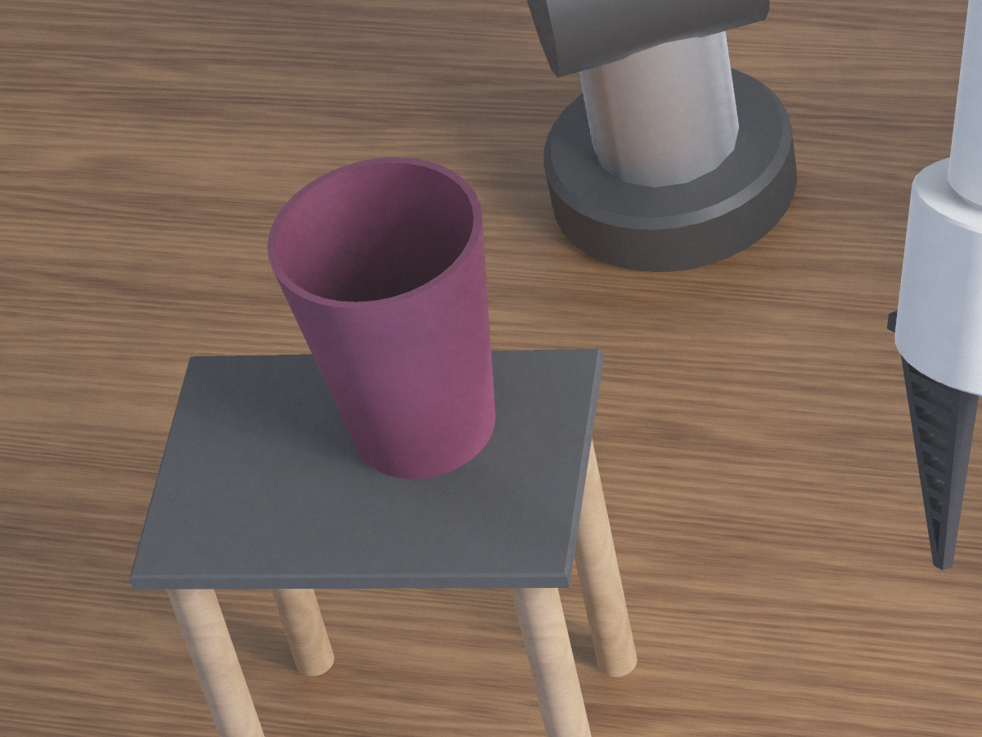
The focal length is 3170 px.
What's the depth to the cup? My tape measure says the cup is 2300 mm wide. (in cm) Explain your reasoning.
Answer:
2300 mm can't be right, so I'll go by the picture.
Actual size ≈ 6.8 cm
Opposite edges: (313, 357), (485, 276)
Size in the image = √((485 - 313)² + (357 - 276)²) = 190 px
Distance from the camera = focal length × actual size / size in the image = 3170 × 6.8 / 190 = 113.5 cm
